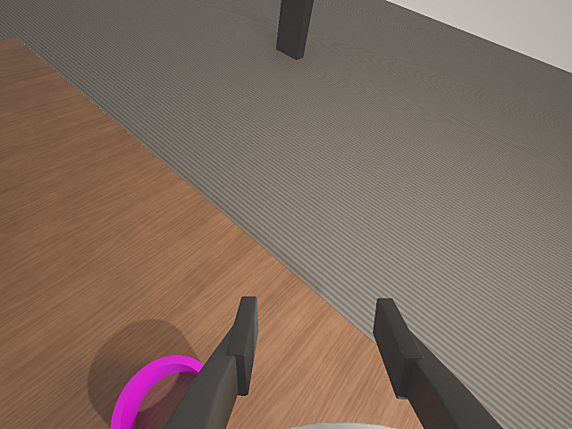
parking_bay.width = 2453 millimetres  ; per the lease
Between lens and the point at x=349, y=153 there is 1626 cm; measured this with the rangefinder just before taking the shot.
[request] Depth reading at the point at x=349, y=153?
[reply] Roughly 1626 millimetres. The 1626 cm figure must have the wrong number or unit.
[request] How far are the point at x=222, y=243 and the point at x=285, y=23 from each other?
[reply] 2294 millimetres.
